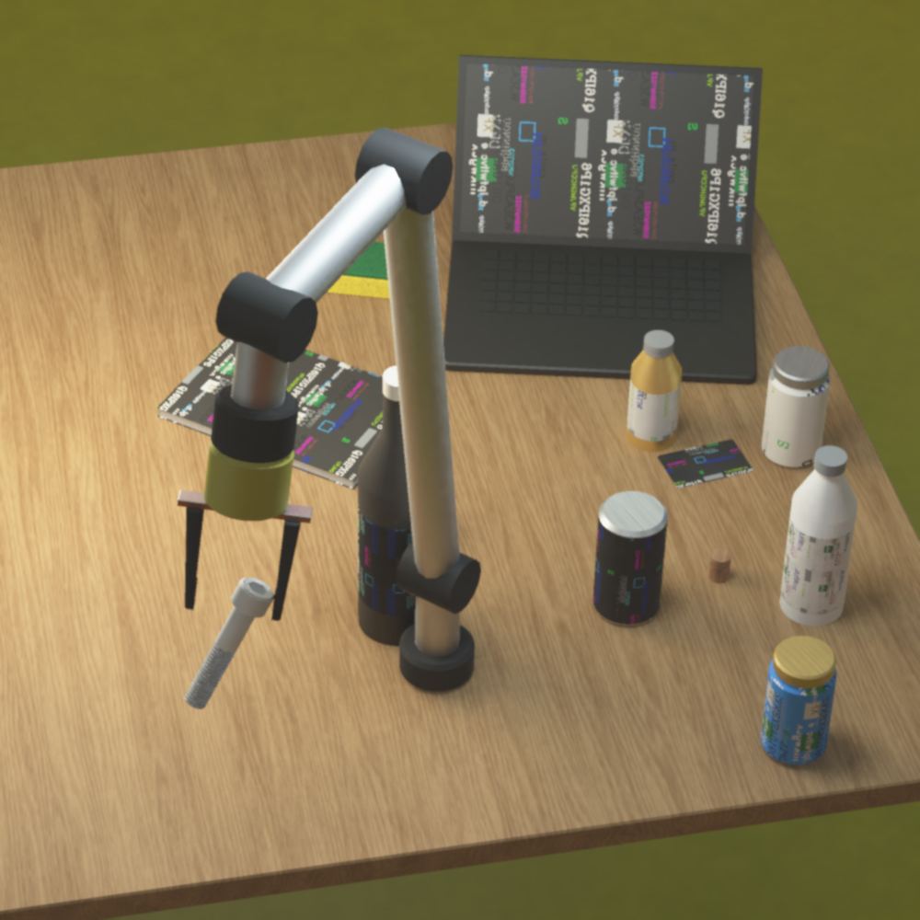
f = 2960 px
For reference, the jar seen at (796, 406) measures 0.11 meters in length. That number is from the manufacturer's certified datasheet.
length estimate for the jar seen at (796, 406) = 0.11 meters
